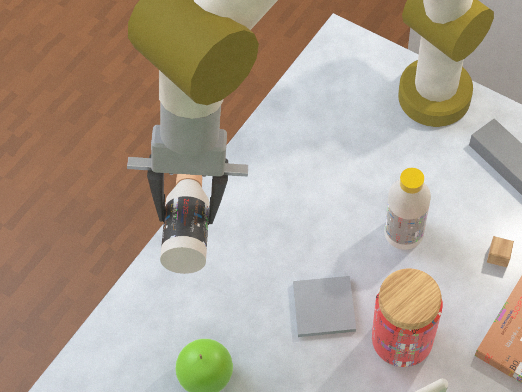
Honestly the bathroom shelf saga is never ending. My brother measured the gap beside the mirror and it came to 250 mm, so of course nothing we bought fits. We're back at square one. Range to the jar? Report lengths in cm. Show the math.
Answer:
Physical size: about 7.5 cm
Endpoints: (374, 311), (437, 324)
Size in the image = sqrt((437 - 374)^2 + (324 - 311)^2) = 64 px
Focal length: about 950 px
Distance from the camera = focal length * physical size / size in the image = 950 * 7.5 / 64 = 111.3 cm
